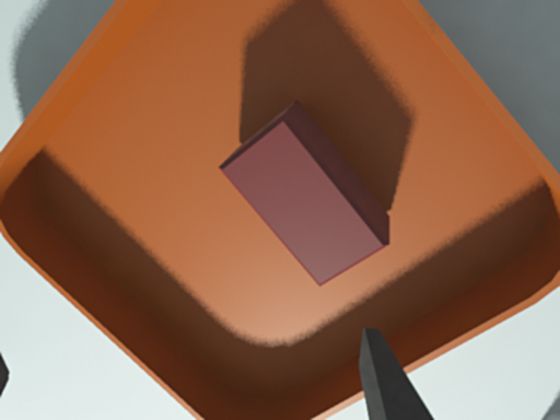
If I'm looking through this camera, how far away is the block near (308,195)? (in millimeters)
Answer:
It's roughly 151 mm from the lens.
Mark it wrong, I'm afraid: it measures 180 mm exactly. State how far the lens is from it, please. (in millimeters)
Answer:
Based on your figure, 180 mm.
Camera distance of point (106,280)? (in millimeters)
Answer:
It's 246 mm away.
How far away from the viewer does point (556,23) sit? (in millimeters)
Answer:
It's 172 mm away.
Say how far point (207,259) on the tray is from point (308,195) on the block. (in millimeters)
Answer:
76 mm
